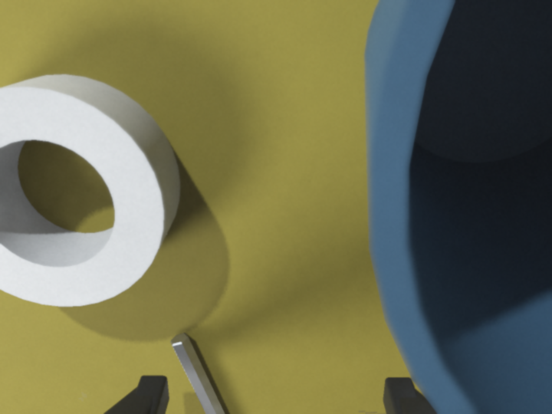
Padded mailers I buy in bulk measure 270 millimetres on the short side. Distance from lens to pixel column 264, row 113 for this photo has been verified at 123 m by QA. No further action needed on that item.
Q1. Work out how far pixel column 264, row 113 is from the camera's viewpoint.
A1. I think there's been a mix-up: it looks like 123 millimetres, not 123 m.

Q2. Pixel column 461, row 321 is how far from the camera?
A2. about 61 millimetres

